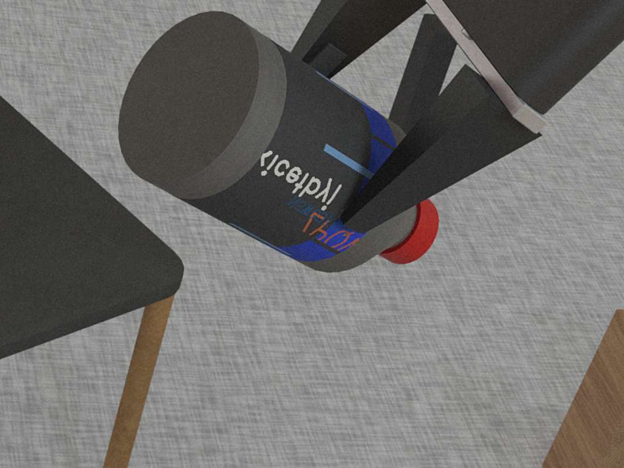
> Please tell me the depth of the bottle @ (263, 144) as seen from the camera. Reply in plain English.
Looks like 543 mm.
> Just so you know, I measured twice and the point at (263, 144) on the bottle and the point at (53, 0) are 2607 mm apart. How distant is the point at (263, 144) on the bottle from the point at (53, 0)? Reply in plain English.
2607 mm, as you mentioned.
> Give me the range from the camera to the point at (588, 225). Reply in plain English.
2919 mm from the camera.
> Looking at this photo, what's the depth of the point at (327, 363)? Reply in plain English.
It's 2398 mm away.
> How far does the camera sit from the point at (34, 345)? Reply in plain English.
The depth is 1587 mm.
